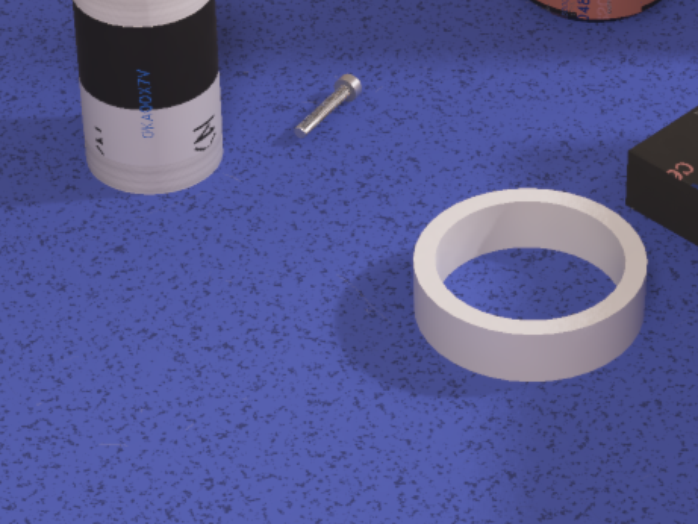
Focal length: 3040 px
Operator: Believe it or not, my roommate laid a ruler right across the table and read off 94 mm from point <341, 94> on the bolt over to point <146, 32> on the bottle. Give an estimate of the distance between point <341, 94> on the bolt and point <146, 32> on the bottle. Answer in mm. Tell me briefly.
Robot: Straight line: 94 mm.
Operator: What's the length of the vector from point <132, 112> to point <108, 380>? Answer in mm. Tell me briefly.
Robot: 97 mm
